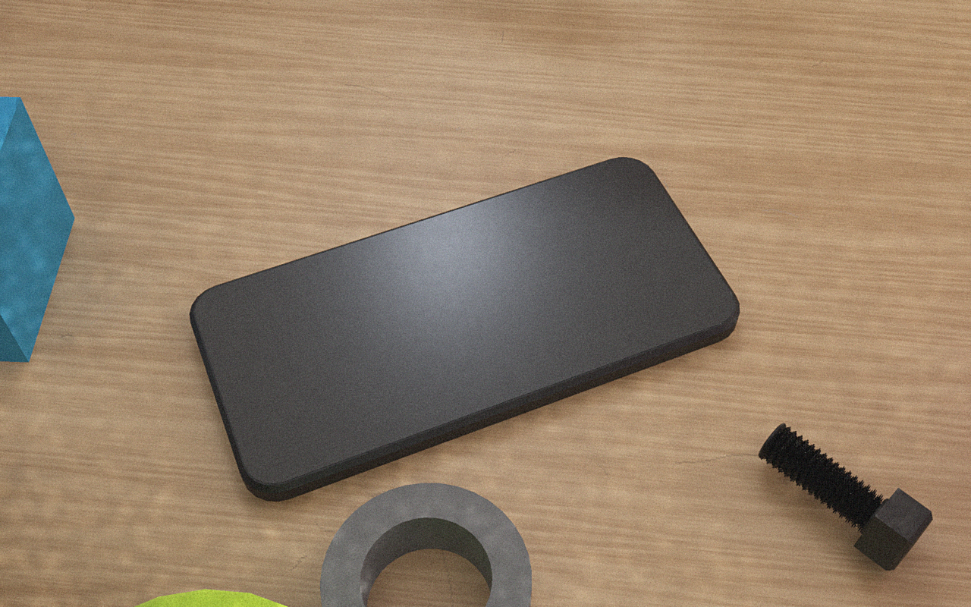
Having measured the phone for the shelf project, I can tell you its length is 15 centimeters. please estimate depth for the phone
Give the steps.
Real size ~ 15.0 cm (from the question)
Edges: (217, 403), (700, 242)
Size in pixels = sqrt((700 - 217)**2 + (403 - 242)**2) = 509 px
Focal length ~ 1190 px
Depth = focal length * real size / size in pixels = 1190 * 15.0 / 509 = 35.1 cm
